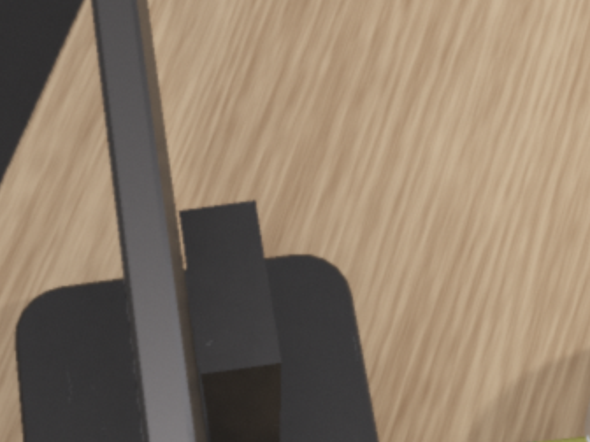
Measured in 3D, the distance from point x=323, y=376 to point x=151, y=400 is 512mm.
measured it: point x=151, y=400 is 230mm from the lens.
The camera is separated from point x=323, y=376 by 716mm.
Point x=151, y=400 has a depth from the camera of 230mm.
